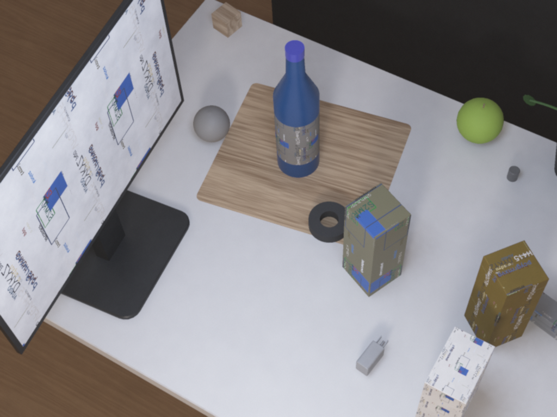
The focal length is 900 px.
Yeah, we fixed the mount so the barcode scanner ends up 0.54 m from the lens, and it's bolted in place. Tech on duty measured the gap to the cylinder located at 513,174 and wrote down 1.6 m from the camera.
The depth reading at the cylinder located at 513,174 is 1.6 m.
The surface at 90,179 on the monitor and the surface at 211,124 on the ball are 0.34 m apart.
